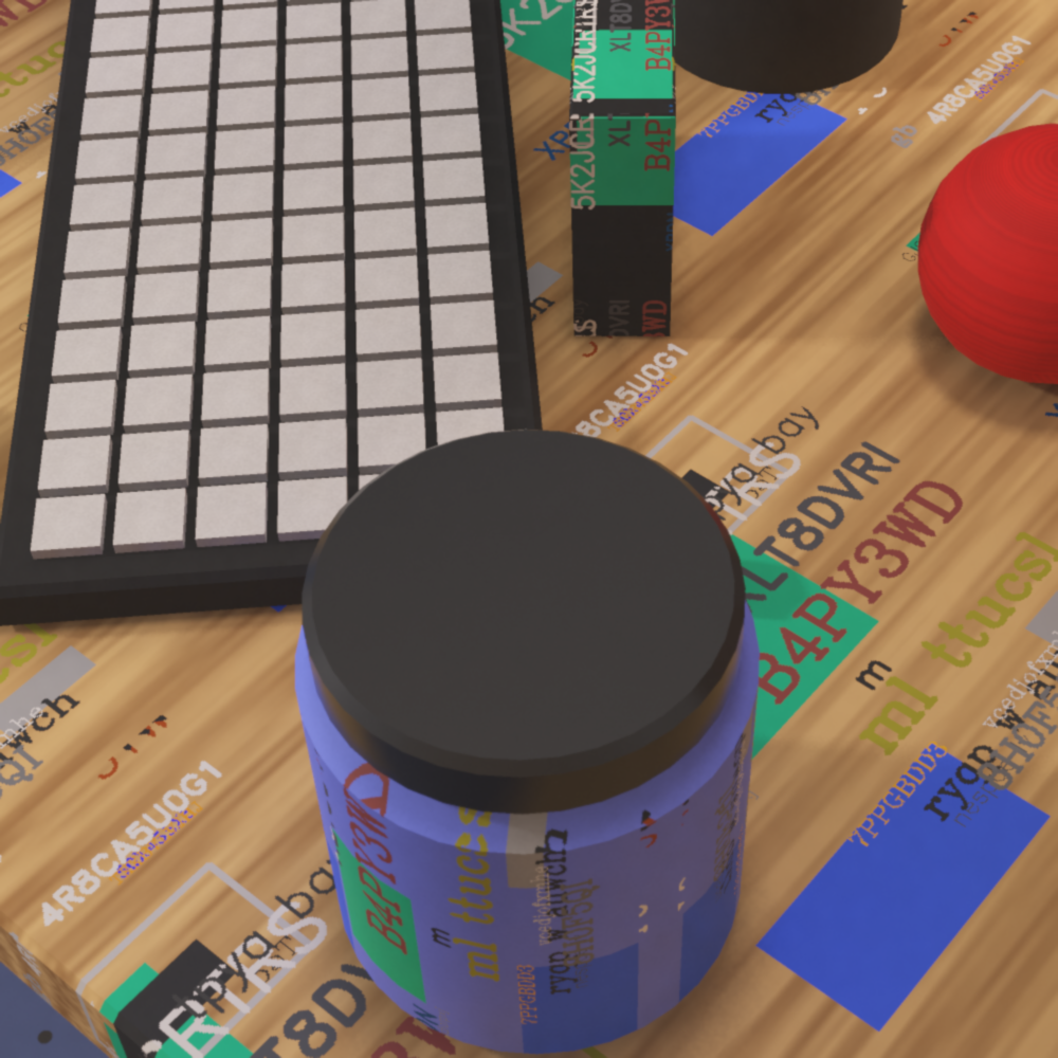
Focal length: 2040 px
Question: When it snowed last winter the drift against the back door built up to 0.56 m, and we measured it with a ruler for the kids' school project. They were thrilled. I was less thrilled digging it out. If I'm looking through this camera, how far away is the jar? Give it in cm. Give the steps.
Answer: Physical span ~ 8.0 cm
Opposite edges: (316, 785), (756, 695)
Apparent span = sqrt((756 - 316)**2 + (785 - 695)**2) = 449 px
Distance = focal length * physical span / apparent span = 2040 * 8.0 / 449 = 36.3 cm
